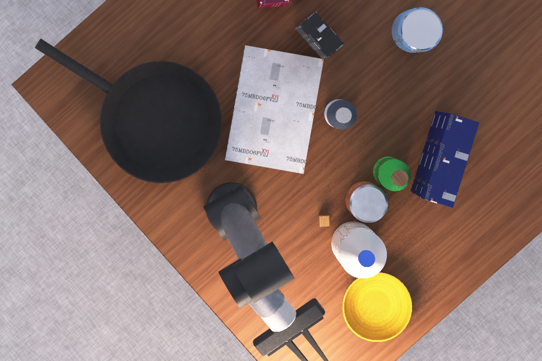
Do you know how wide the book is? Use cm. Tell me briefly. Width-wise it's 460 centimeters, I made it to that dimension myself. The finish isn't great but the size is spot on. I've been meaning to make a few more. That 460 centimeters doesn't fit this picture. I'd estimate 16 centimeters.
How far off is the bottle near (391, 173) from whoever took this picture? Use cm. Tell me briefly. I'd say 352 centimeters.
